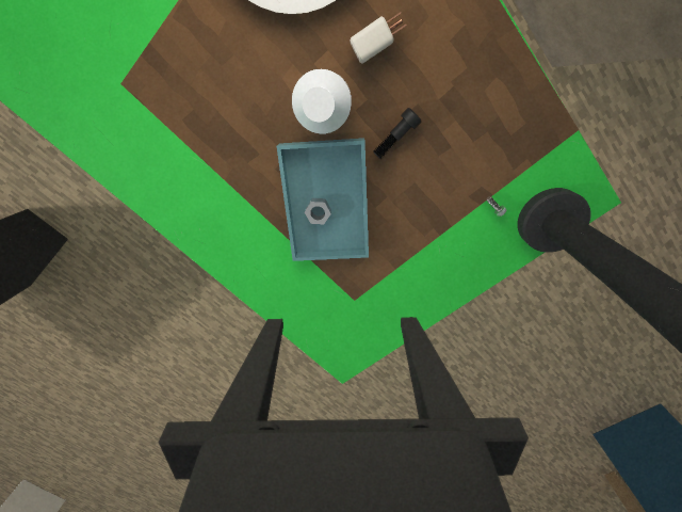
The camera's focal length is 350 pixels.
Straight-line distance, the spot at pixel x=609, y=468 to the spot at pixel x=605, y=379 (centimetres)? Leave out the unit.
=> 68.1
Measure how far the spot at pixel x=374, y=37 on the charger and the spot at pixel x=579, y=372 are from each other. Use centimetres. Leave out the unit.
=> 176.6
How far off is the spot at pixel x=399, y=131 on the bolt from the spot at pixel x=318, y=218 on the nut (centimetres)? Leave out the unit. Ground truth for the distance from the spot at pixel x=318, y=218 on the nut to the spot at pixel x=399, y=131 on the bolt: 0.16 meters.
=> 16
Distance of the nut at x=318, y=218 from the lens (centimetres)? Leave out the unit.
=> 50.4
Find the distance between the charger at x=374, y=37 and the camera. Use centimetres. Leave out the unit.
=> 38.5
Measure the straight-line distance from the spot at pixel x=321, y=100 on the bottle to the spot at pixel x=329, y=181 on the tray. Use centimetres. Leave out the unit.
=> 16.6
